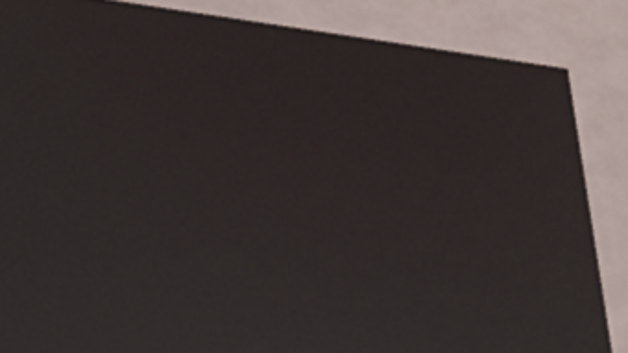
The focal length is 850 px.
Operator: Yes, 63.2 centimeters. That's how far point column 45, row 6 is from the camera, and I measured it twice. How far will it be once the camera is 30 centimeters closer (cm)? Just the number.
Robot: 33.2
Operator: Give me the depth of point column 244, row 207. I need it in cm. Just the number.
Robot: 56.8
